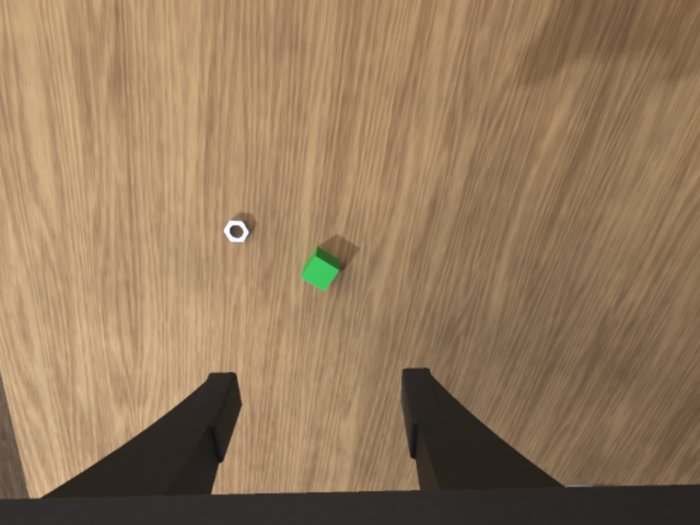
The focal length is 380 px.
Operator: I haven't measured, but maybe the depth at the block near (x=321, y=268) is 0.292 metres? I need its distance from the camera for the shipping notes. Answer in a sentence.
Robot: The camera sees the block near (x=321, y=268) at a depth of 0.233 metres.
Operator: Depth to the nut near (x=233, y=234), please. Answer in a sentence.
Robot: Relative to the camera, the nut near (x=233, y=234) sits at a depth of 0.238 metres.
